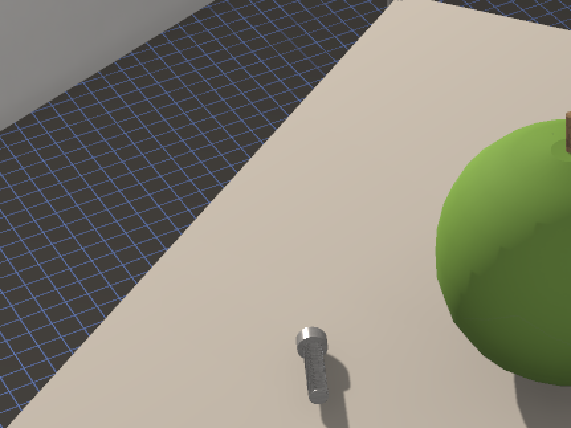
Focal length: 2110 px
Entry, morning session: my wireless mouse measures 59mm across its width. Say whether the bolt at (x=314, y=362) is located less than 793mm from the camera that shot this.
Yes

